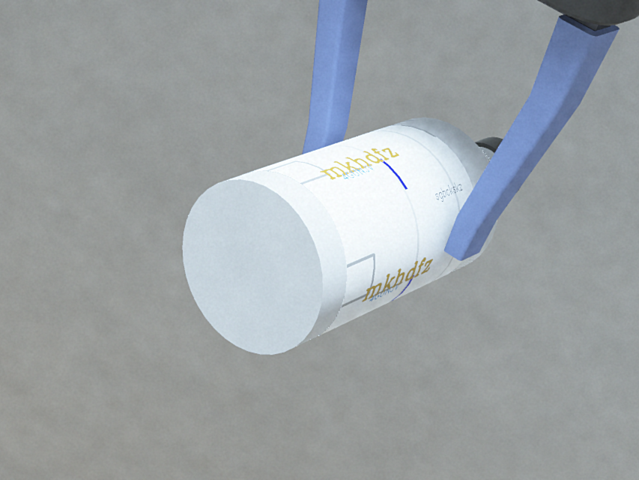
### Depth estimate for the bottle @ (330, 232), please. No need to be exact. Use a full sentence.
The camera depth at the bottle @ (330, 232) is 60 cm.

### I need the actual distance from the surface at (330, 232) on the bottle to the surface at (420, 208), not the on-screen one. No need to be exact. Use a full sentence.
As the crow flies, the surface at (330, 232) on the bottle to the surface at (420, 208) is 6 cm.

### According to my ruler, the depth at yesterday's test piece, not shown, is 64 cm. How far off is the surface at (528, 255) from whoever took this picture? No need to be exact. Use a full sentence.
Measured from the camera, the surface at (528, 255) is 106 cm away.

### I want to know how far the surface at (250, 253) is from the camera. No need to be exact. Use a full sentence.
The distance between the lens and the surface at (250, 253) is 62 cm.

